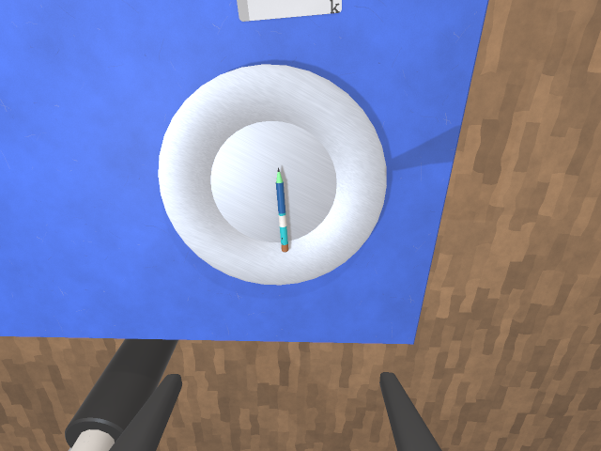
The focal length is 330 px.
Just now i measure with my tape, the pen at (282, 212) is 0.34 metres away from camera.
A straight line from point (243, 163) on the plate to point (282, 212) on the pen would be 0.06 metres long.
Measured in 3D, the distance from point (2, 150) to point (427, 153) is 0.42 metres.
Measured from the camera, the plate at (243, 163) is 0.33 metres away.
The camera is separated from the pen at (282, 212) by 0.34 metres.
